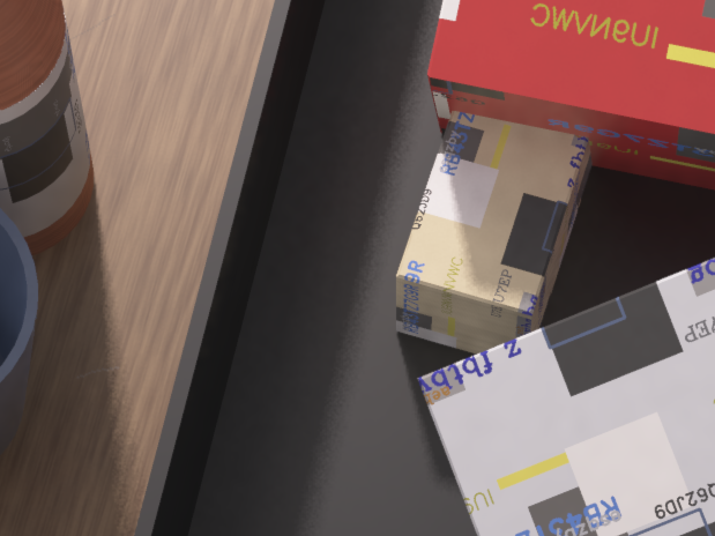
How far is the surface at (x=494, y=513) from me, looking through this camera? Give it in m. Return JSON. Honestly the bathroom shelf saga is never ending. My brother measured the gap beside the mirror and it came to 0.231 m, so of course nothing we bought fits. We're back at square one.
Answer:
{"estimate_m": 0.952}
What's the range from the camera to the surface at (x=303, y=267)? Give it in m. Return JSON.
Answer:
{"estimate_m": 1.07}
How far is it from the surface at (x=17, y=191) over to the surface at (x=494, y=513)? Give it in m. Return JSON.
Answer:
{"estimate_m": 0.178}
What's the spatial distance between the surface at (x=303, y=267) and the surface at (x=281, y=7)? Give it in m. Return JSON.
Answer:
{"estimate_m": 0.088}
